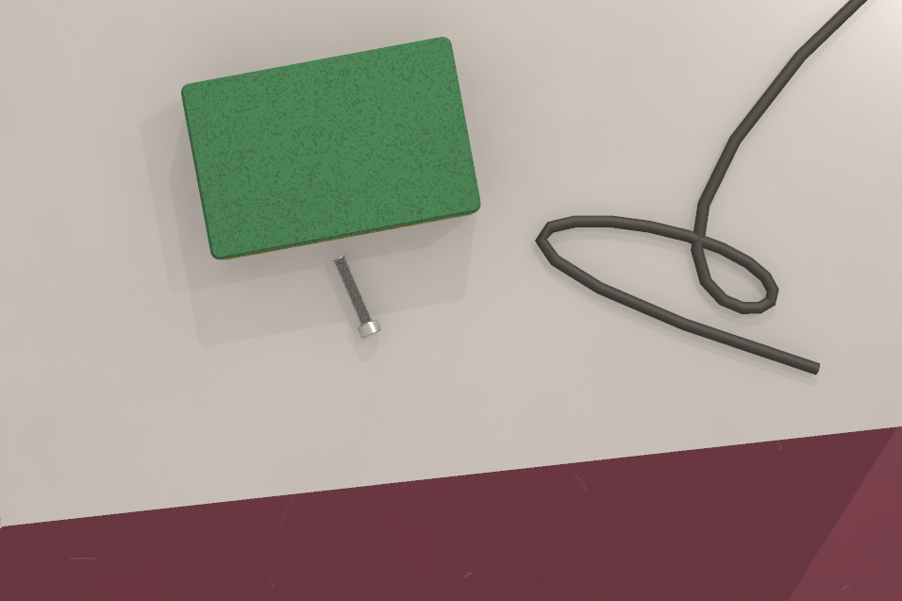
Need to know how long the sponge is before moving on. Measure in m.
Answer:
About 0.092 m
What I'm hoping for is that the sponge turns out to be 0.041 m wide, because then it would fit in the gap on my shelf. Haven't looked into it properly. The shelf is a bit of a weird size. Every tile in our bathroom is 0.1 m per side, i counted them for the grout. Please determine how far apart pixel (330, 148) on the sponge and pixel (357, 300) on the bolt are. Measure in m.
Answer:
About 0.055 m
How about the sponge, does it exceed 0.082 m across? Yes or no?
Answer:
No
